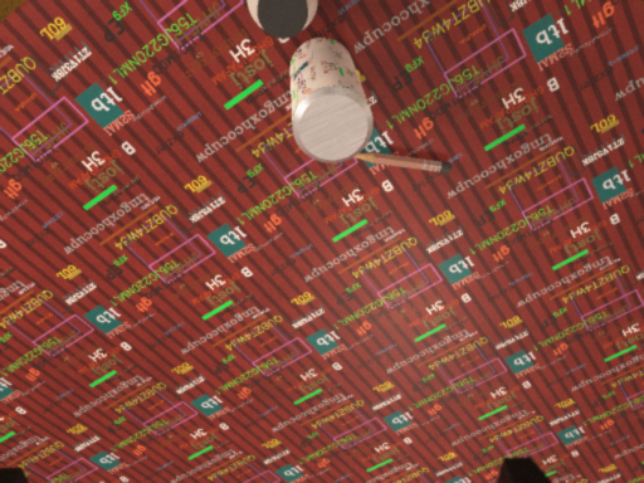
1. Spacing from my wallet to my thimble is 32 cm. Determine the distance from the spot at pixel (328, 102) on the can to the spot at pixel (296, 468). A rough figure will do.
57 cm
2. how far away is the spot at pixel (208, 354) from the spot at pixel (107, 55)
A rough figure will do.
34 cm
